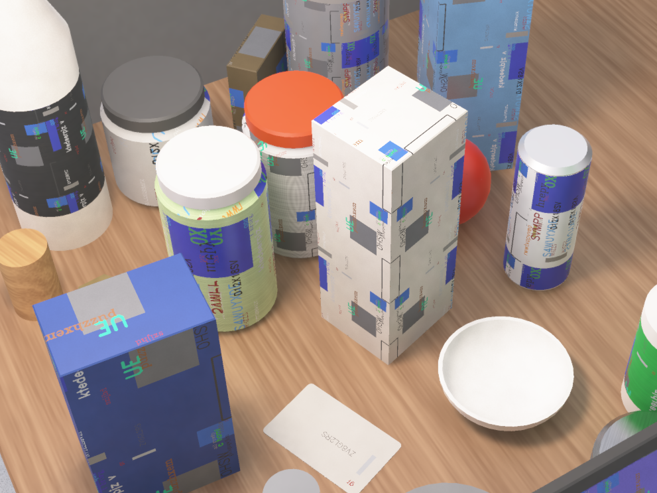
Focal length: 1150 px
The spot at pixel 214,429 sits 75 centimetres from the camera.
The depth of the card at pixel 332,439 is 81 centimetres.
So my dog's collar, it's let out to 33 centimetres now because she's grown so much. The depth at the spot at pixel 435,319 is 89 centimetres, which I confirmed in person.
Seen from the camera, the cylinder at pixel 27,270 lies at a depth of 86 centimetres.
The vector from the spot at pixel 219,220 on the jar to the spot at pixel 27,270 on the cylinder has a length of 17 centimetres.
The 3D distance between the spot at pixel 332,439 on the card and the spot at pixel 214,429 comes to 10 centimetres.
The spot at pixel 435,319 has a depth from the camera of 89 centimetres.
